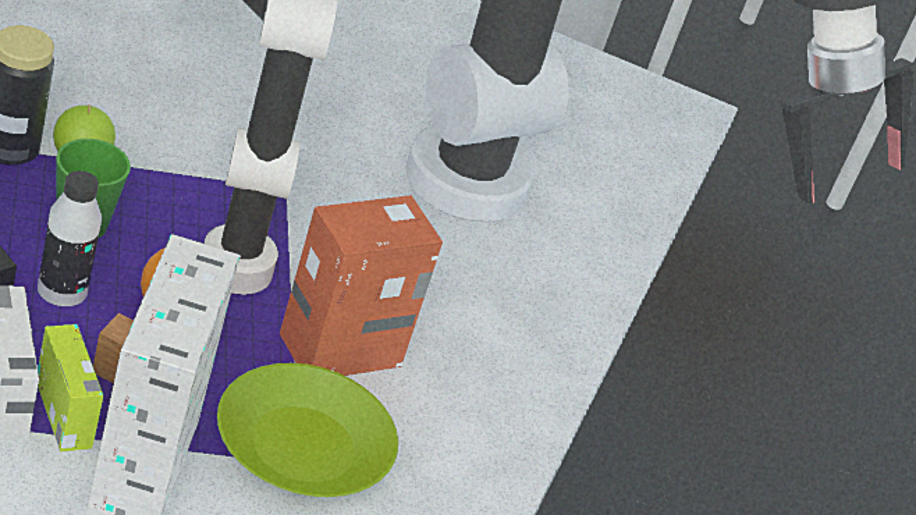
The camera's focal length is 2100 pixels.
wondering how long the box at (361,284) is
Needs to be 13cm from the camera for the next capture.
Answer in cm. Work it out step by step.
Depth ≈ 193.7 cm
Endpoints: (337, 372), (385, 197)
Span in pixels = √((385 − 337)² + (372 − 197)²) = 181 px
True span = depth × span in pixels ÷ focal length = 193.7 × 181 ÷ 2100 = 16.7 cm
